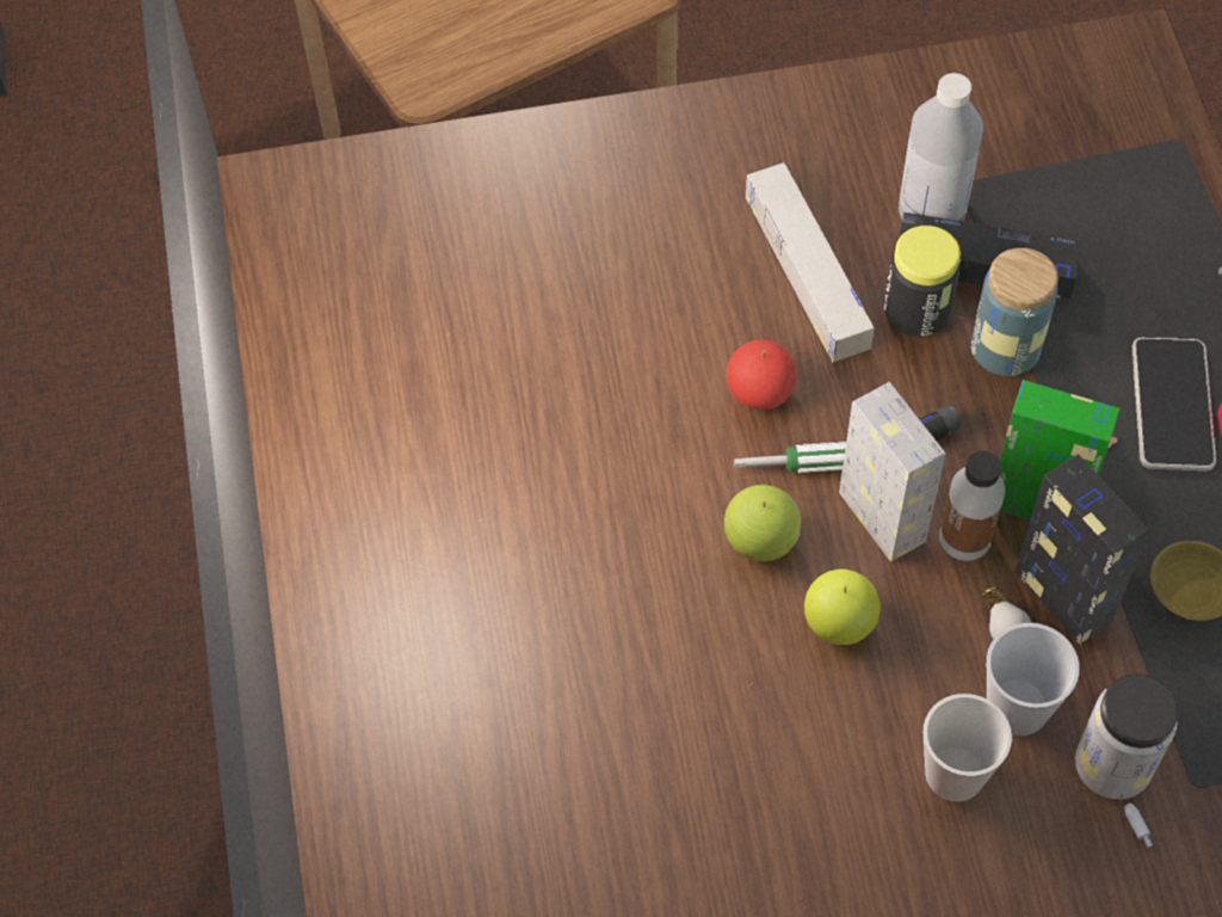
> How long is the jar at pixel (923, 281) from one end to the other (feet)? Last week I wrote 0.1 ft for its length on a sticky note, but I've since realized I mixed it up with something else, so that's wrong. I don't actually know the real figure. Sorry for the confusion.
~0.4 ft.
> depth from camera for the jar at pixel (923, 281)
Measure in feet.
~6.8 ft.
